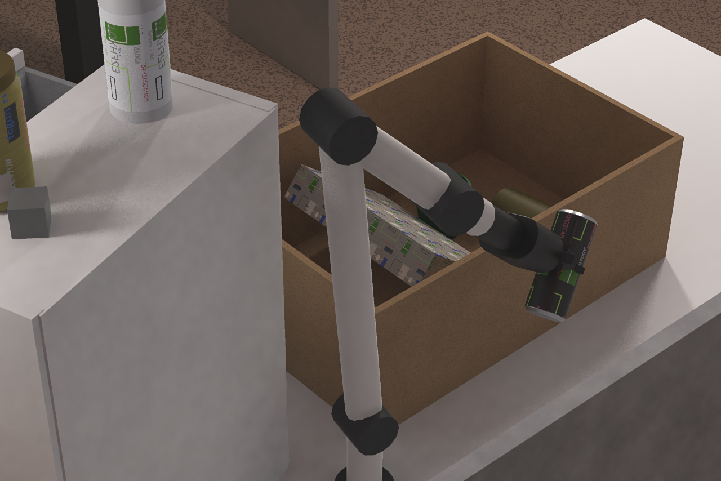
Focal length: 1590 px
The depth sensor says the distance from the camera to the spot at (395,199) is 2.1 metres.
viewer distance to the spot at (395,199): 2.1 metres.
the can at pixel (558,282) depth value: 1.6 metres.
